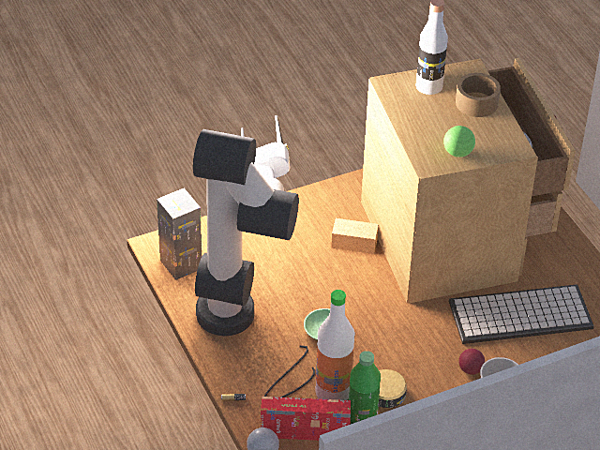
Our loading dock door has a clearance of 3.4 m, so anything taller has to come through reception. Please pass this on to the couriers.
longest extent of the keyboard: 0.3 m.
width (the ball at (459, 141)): 0.06 m.
